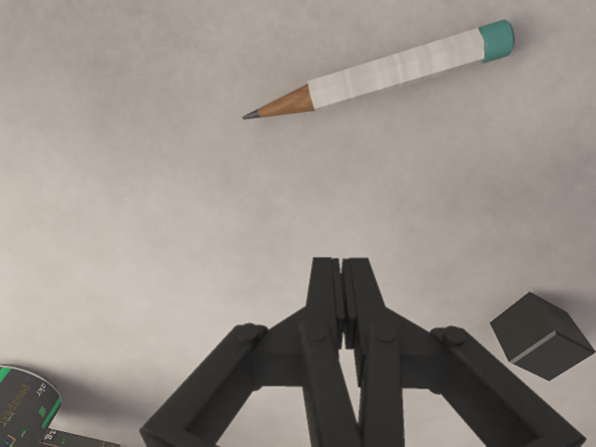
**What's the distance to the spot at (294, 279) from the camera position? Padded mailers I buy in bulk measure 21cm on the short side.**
18.5cm

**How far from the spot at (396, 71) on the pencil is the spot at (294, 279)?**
10.4cm

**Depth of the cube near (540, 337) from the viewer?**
16.6cm

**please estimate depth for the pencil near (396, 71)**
12.1cm

